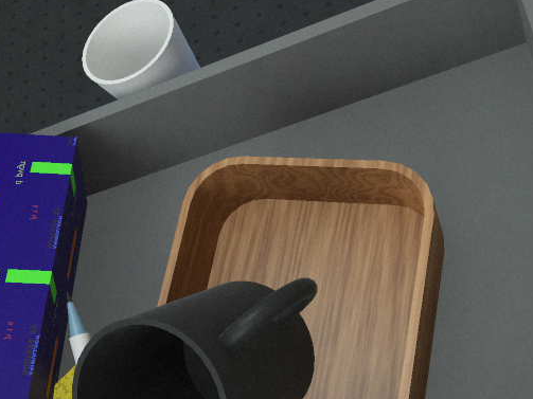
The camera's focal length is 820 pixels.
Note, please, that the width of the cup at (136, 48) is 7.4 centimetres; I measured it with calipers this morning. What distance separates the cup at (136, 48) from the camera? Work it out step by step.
Actual span ≈ 7.4 cm (your figure)
Opposite edges: (86, 73), (178, 27)
Span in pixels = √((178 - 86)² + (73 - 27)²) = 103 px
Distance from the camera = focal length · actual span / span in pixels = 820 · 7.4 / 103 = 58.9 cm
